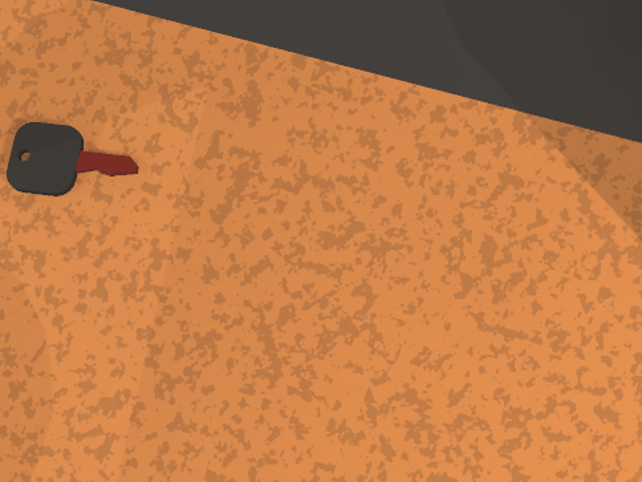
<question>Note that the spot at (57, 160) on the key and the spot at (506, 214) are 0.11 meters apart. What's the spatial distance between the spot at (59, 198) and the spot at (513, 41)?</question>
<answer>0.11 meters.</answer>
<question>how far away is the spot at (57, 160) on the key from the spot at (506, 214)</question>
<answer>0.11 meters.</answer>
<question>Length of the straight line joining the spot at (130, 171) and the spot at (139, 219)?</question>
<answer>0.01 meters.</answer>
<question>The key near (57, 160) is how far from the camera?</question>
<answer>1.08 meters.</answer>
